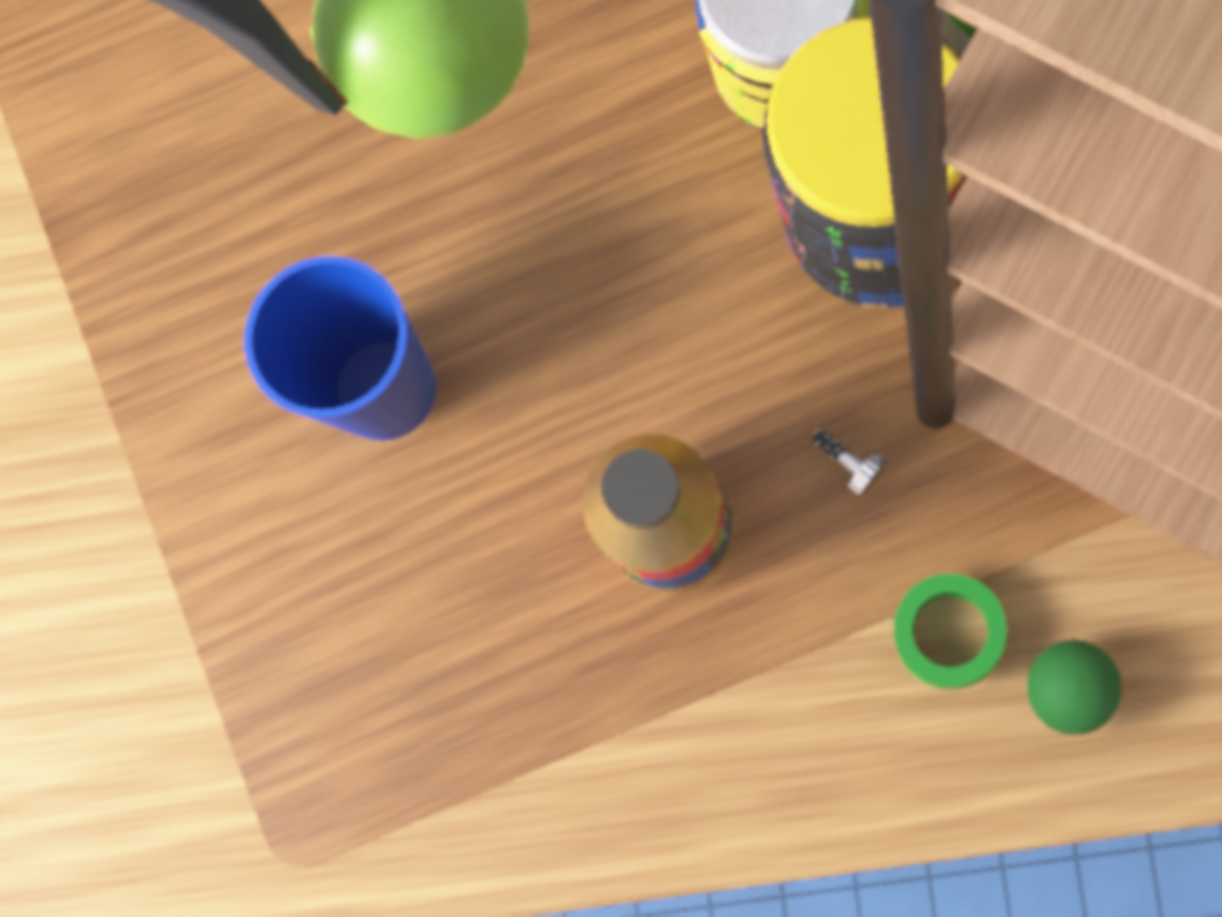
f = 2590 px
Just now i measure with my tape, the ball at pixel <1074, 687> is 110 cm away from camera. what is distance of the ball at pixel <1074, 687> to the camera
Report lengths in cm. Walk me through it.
Depth ≈ 110.0 cm (as stated)
No estimate is needed, so the answer is 110.0 cm.
